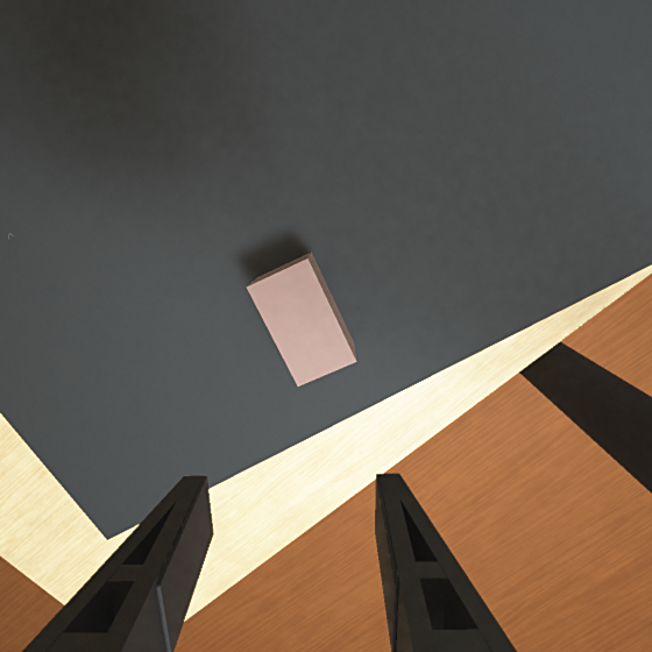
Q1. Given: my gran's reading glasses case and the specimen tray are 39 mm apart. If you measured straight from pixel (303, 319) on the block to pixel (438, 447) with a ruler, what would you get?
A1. 894 mm

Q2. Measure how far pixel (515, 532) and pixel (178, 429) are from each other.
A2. 1098 mm

